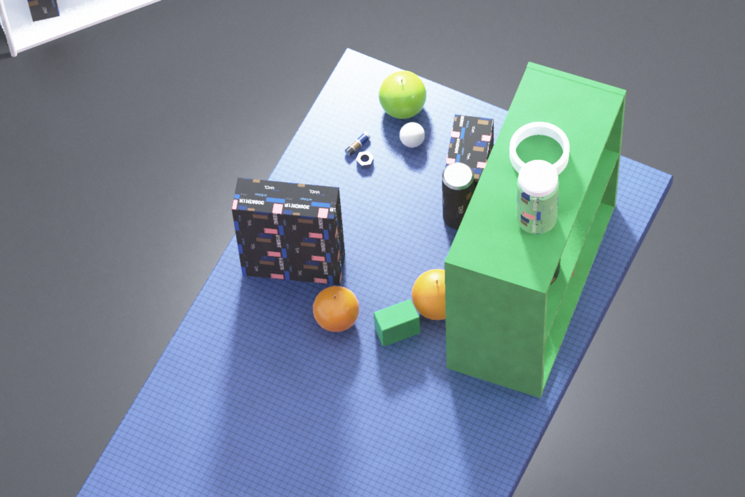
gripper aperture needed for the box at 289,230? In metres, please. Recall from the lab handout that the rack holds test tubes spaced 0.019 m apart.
0.18
